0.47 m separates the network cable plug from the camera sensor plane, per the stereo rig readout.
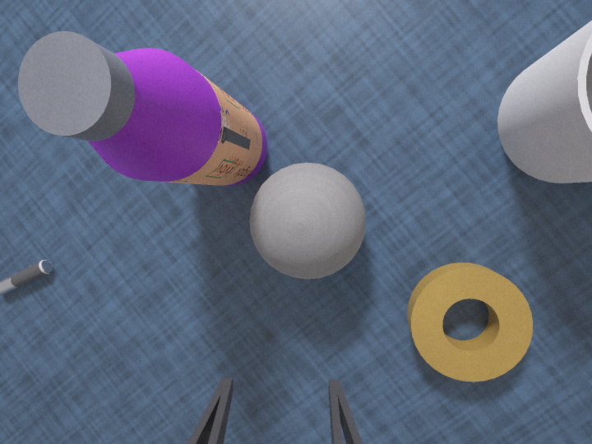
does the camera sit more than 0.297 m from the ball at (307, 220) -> No
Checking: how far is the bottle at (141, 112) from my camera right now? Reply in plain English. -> 0.137 m, roughly.
